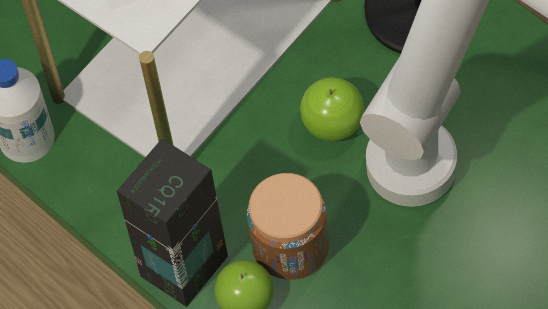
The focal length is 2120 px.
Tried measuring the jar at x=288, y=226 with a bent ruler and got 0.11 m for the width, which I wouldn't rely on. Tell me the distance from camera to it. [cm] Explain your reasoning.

Physical size ≈ 8.5 cm
Endpoints: (249, 231), (326, 221)
Apparent size = sqrt((326 - 249)^2 + (231 - 221)^2) = 78 px
Distance = focal length * physical size / apparent size = 2120 * 8.5 / 78 = 231.0 cm
